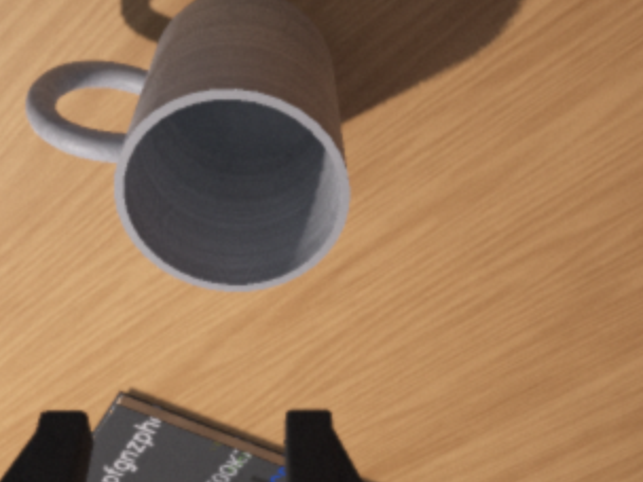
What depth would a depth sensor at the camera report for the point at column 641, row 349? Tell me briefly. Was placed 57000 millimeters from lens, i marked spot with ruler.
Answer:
It looks closer to 414 millimeters, so I'd double-check that 57000 millimeters.
